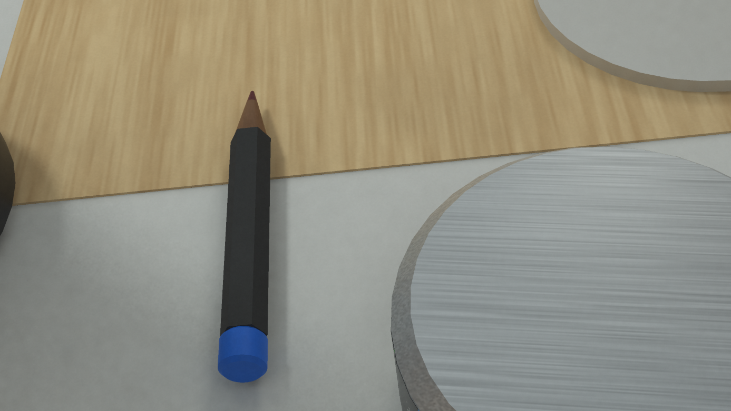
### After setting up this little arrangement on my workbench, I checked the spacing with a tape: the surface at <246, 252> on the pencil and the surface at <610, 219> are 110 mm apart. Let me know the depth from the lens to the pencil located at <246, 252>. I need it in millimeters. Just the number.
297

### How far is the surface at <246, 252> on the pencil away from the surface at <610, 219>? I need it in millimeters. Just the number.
110

